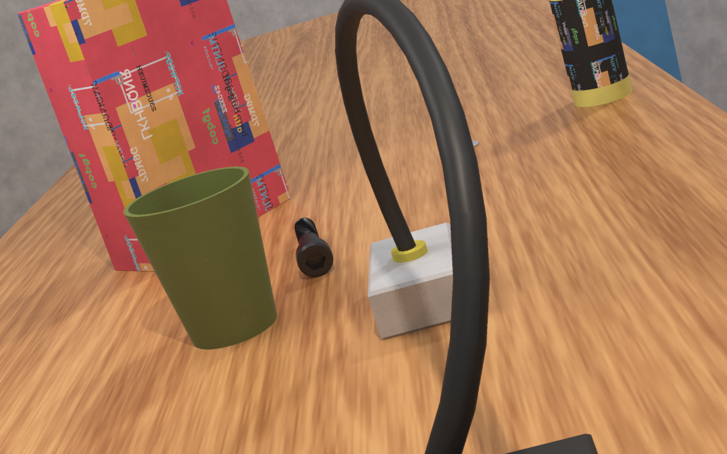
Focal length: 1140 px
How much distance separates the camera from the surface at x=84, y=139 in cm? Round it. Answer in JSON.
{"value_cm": 89}
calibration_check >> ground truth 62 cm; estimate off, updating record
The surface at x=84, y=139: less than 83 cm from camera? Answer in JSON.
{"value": true}
